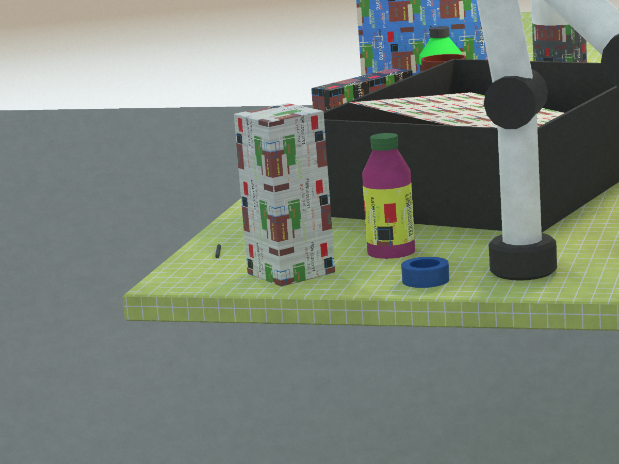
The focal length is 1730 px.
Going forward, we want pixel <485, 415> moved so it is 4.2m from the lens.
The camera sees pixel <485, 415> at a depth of 3.6m.
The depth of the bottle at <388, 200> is 1.9m.
